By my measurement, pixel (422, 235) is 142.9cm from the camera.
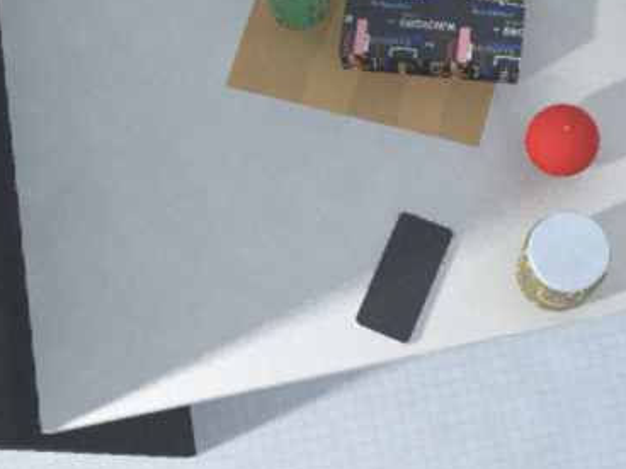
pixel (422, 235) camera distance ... 142.9cm
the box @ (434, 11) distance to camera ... 144.3cm
